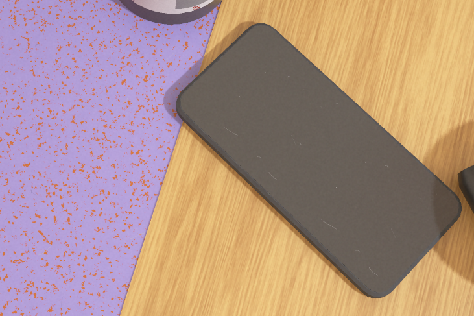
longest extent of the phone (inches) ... 6
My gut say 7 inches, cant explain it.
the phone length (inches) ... 6
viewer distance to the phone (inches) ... 21
